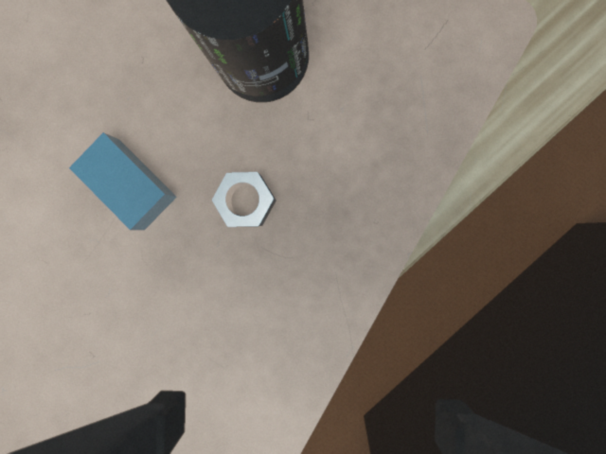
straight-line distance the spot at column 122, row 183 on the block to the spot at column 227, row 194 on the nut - 6 cm.
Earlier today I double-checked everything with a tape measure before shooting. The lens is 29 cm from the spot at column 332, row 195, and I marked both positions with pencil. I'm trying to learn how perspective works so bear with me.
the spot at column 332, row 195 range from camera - 29 cm.
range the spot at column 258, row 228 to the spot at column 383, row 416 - 93 cm.
